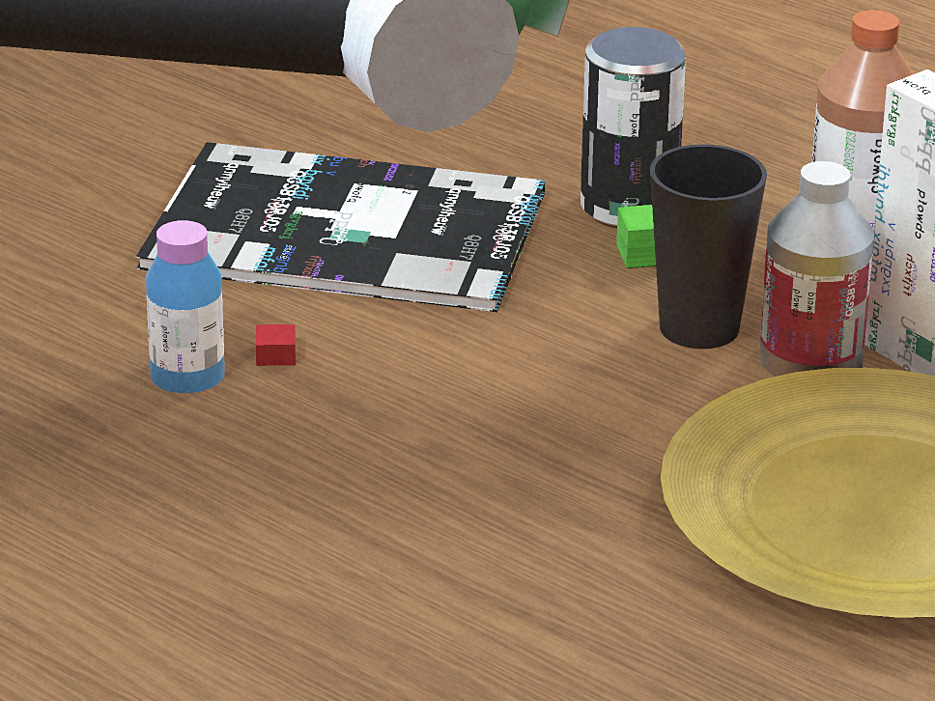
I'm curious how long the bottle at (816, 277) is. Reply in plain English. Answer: It's about 0.13 meters long.
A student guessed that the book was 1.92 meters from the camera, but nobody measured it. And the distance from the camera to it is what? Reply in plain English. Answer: I'd estimate 2.04 meters.
